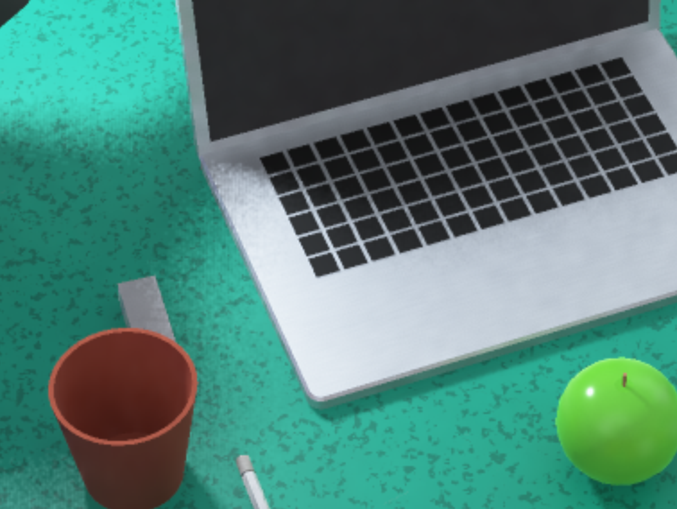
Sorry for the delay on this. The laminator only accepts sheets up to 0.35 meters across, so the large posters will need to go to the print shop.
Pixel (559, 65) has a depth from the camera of 1.86 meters.
